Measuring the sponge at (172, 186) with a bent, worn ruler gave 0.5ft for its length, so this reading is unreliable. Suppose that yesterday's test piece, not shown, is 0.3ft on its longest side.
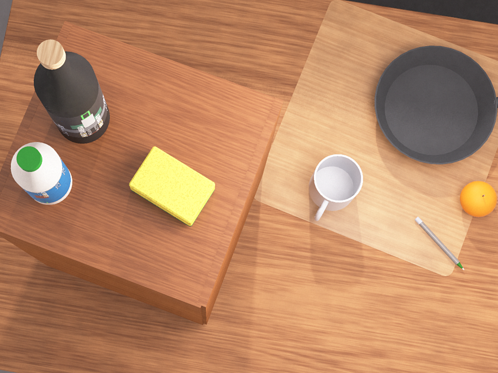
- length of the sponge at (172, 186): 0.3ft
